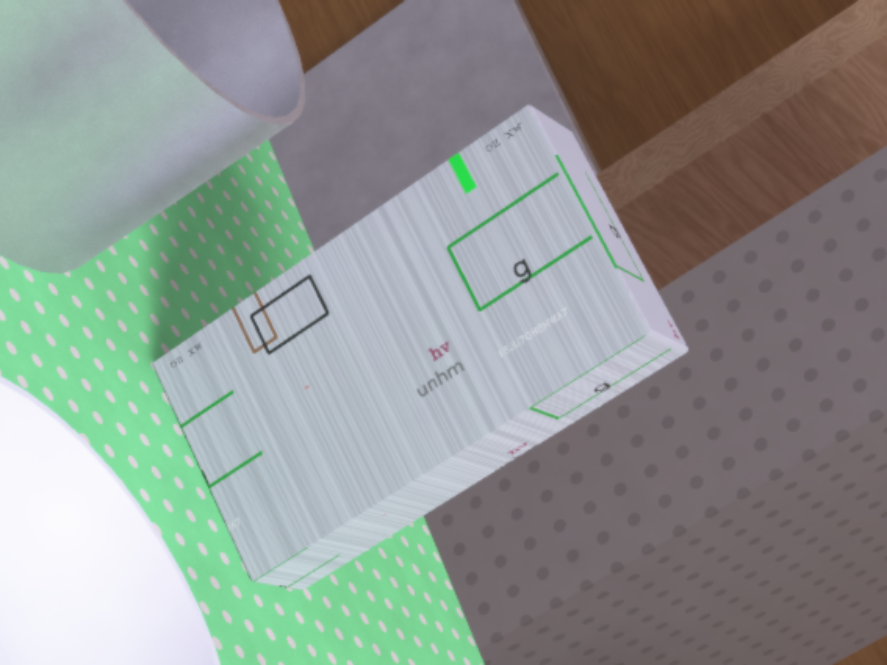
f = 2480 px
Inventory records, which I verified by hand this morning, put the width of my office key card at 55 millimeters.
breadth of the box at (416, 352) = 97 millimeters
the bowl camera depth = 699 millimeters
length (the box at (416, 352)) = 167 millimeters
